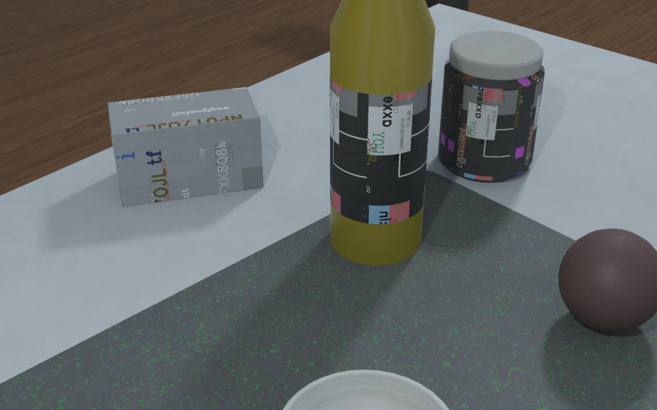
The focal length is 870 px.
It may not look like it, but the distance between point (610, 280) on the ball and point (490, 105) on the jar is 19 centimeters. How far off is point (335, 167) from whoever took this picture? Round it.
It's 57 centimeters away.
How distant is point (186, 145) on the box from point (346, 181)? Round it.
14 centimeters
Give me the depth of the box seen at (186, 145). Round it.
Depth: 64 centimeters.
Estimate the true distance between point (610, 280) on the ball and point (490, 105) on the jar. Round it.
I get 19 centimeters.
